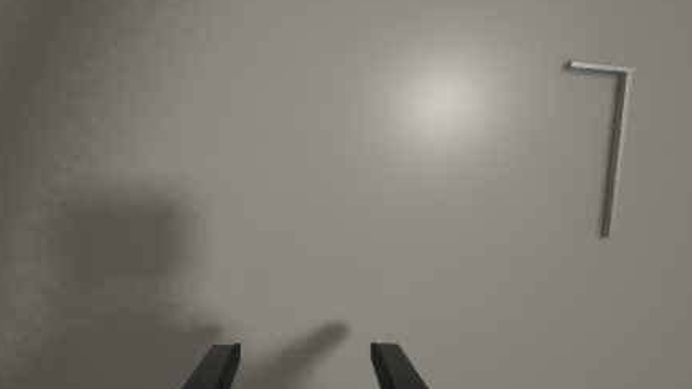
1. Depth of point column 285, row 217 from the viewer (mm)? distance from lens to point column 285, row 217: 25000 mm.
That 25000 mm doesn't fit this picture. I'd estimate 146 mm.
